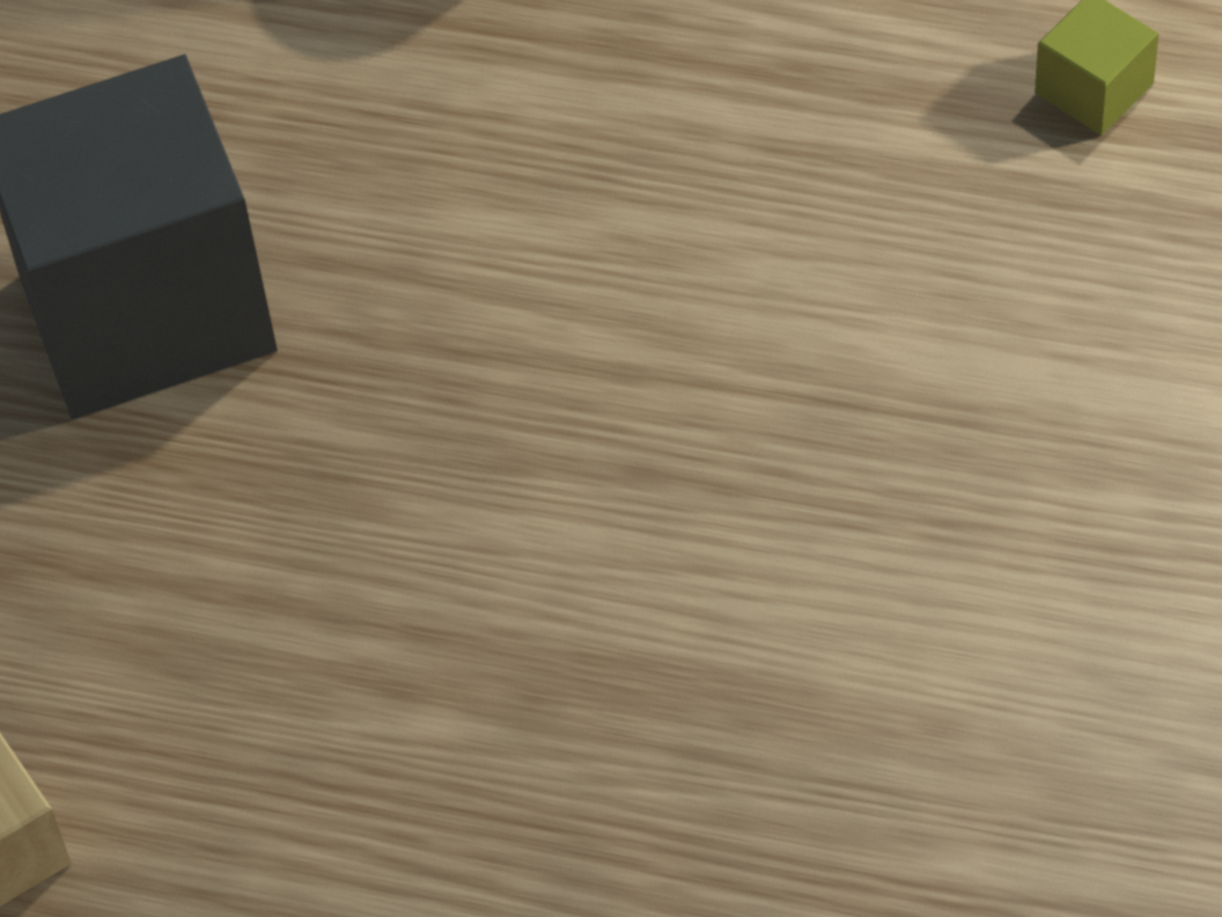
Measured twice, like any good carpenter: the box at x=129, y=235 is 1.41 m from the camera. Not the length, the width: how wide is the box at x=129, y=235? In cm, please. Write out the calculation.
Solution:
Distance from the camera = 141.0 cm (from the question)
Endpoints: (17, 272), (244, 197)
Size in the image = sqrt((244 - 17)^2 + (272 - 197)^2) = 239 px
Focal length: about 4000 px
Real size = distance from the camera * size in the image / focal length = 141.0 * 239 / 4000 = 8.4 cm
